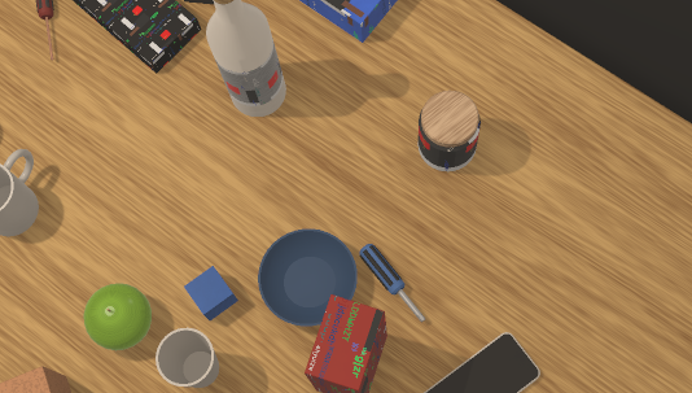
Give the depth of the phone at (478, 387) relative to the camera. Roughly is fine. The phone at (478, 387) sits about 1.3 m away.
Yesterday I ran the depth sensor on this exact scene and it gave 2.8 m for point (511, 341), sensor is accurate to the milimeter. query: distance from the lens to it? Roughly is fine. That's 2.8 m.
